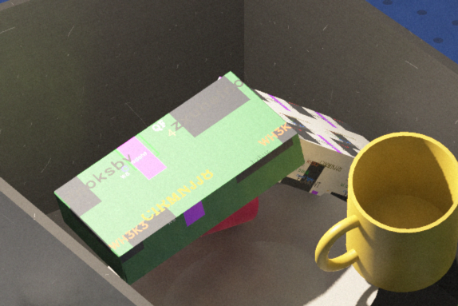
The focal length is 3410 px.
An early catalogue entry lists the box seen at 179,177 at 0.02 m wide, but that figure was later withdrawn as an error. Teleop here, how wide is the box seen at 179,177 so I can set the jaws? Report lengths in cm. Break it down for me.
Depth ≈ 265.2 cm
Edge pixels: (146, 128), (214, 225)
Apparent size = √((214 - 146)² + (225 - 128)²) = 118 px
Real size = depth · apparent size / focal length = 265.2 · 118 / 3410 = 9.2 cm
